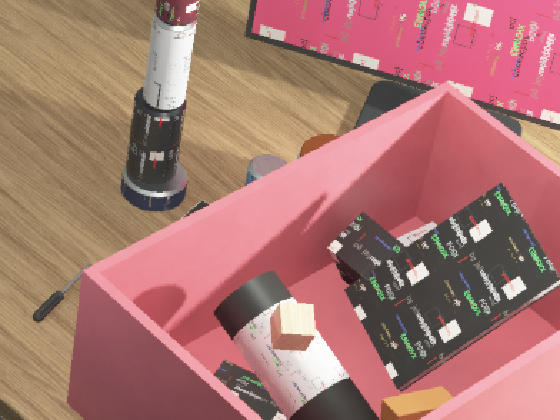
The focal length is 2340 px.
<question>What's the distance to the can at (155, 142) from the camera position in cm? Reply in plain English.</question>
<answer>The range from the camera to the can at (155, 142) is 297 centimeters.</answer>
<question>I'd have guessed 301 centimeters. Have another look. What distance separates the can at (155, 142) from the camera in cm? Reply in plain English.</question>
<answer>The distance from the camera to the can at (155, 142) is 297 centimeters.</answer>
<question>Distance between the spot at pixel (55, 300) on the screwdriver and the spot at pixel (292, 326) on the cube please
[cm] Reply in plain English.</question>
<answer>The 3D distance between the spot at pixel (55, 300) on the screwdriver and the spot at pixel (292, 326) on the cube comes to 37 centimeters.</answer>
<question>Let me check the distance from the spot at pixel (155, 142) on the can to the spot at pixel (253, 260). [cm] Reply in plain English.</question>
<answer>A string stretched from the spot at pixel (155, 142) on the can to the spot at pixel (253, 260) would measure 22 centimeters.</answer>
